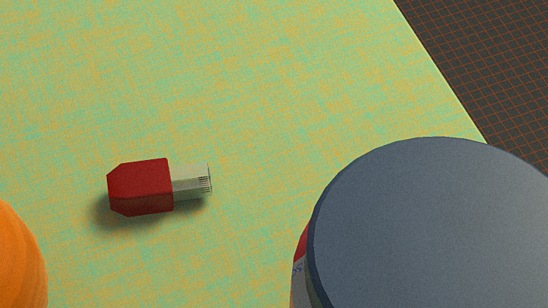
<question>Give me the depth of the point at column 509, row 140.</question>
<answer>1622 mm</answer>
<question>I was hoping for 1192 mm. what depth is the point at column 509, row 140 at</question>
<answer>1622 mm</answer>
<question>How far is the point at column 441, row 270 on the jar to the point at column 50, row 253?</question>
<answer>171 mm</answer>
